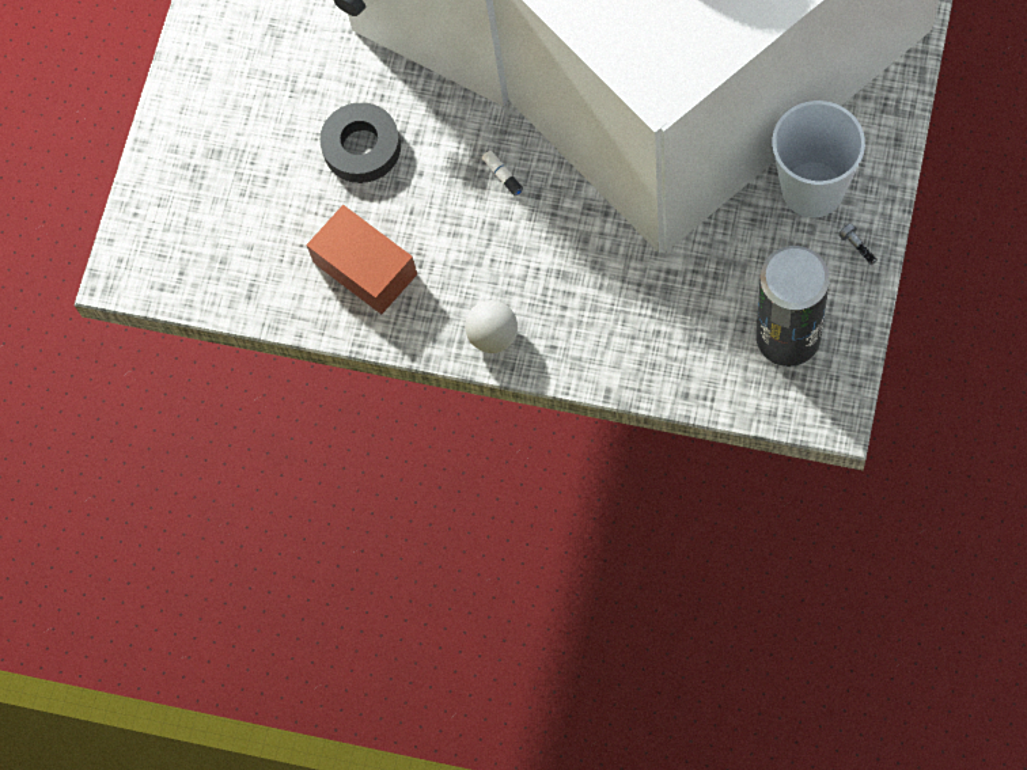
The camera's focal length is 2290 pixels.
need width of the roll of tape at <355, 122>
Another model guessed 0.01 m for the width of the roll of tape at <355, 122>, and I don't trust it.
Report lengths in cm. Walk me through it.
Depth ≈ 191.8 cm
Edges: (324, 154), (397, 130)
Size in pixels = sqrt((397 - 324)^2 + (154 - 130)^2) = 77 px
Physical size = depth * size in pixels / focal length = 191.8 * 77 / 2290 = 6.4 cm
